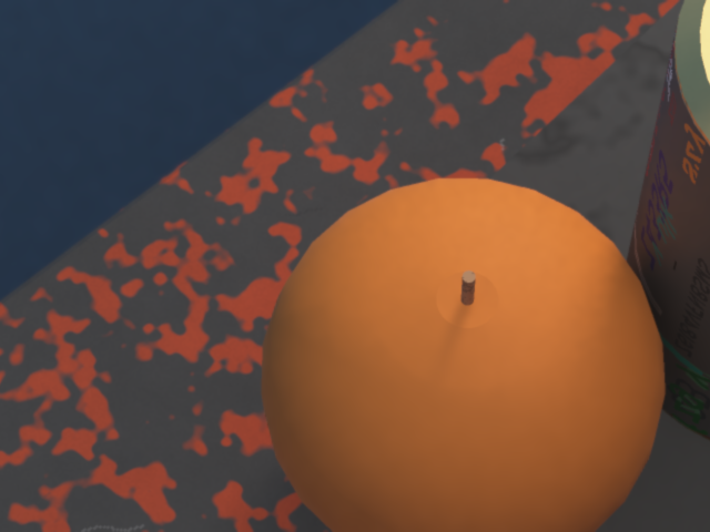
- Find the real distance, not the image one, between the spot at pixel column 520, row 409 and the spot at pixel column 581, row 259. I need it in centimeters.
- About 3.5 centimetres
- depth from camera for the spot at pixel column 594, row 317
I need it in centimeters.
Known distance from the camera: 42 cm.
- 42 centimetres
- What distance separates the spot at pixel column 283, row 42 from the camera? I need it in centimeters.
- About 124.3 centimetres
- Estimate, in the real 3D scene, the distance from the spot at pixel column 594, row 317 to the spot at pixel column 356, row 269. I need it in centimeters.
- About 4.7 centimetres
